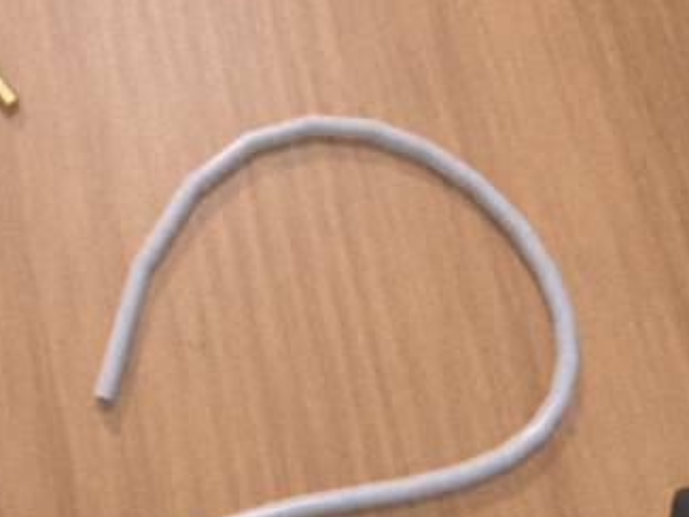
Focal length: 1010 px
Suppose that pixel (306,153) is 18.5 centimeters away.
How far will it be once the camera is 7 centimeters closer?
11.5 centimeters

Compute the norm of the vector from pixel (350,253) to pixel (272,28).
4.6 centimeters

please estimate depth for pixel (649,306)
18.7 centimeters

